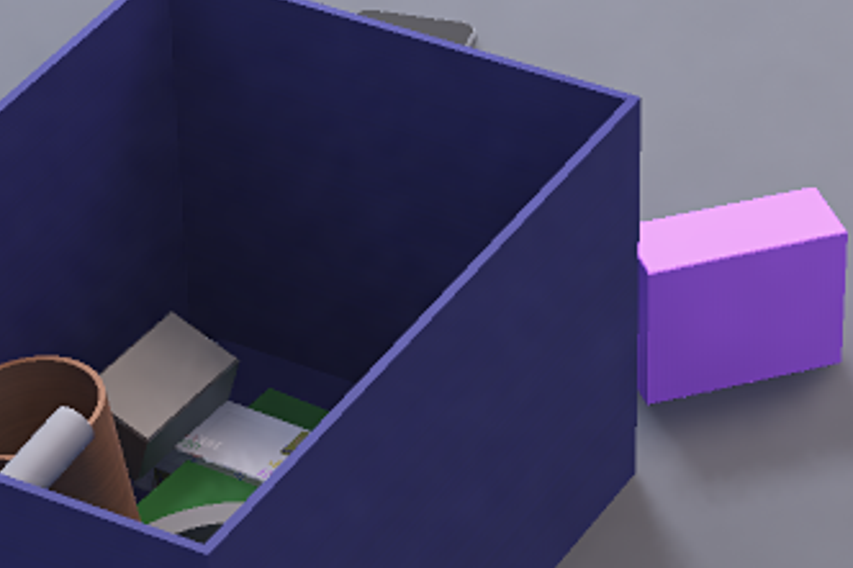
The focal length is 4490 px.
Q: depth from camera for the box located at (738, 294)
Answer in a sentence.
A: The depth at the box located at (738, 294) is 223 cm.
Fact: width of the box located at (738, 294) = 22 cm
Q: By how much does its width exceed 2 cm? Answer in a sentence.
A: It works out to 20 cm.
